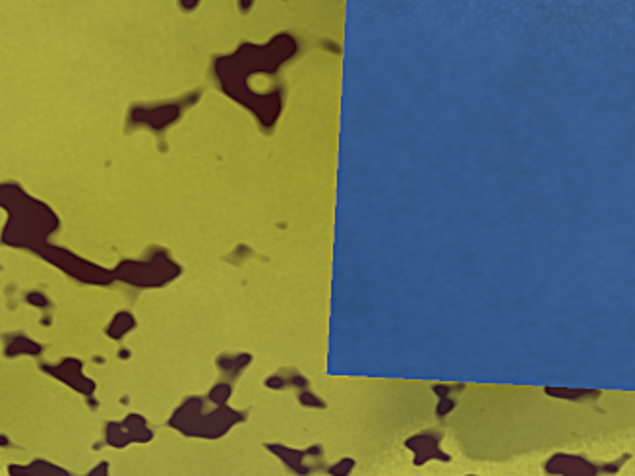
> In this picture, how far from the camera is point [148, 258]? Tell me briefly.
Somewhere near 116 mm.
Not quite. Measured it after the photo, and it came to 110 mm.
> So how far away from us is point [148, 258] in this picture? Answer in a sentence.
No need to estimate: it's 110 mm.
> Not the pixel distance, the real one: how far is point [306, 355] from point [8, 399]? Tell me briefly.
40 mm
